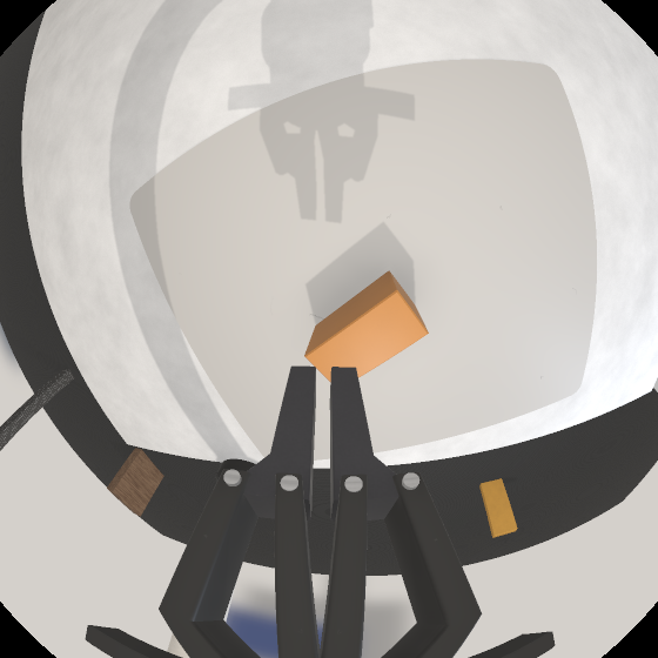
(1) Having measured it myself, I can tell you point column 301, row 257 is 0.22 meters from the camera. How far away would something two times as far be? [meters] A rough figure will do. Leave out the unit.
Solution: 0.44
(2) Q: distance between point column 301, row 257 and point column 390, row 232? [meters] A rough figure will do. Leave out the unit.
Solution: 0.08
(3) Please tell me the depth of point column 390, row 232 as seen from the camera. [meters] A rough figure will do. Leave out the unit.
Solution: 0.2
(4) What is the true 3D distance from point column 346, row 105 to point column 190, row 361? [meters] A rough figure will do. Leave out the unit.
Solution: 0.31
